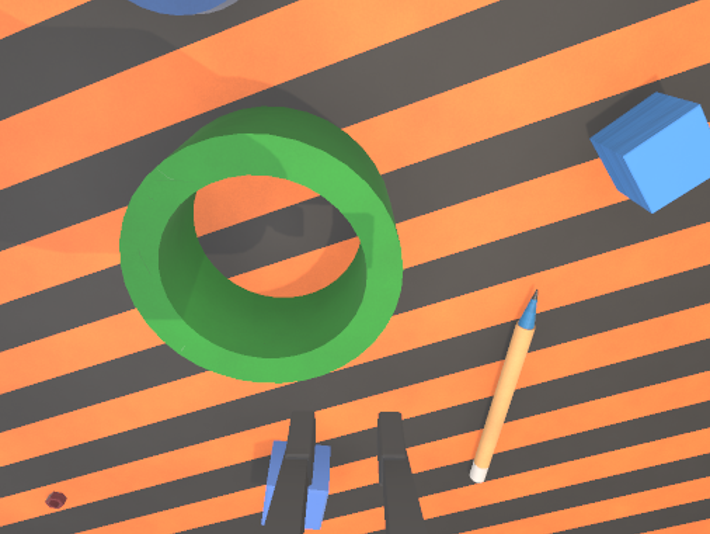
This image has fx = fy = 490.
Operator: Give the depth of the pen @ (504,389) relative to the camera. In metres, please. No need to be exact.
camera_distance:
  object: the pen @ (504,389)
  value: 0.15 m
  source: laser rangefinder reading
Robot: 0.15 m
